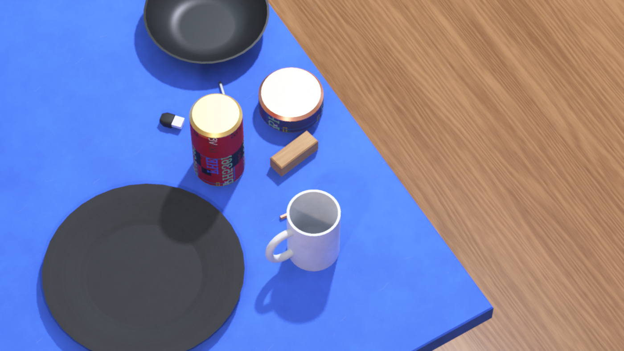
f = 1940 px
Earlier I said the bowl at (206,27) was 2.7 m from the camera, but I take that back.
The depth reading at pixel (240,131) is 2.4 m.
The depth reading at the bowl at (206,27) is 2.6 m.
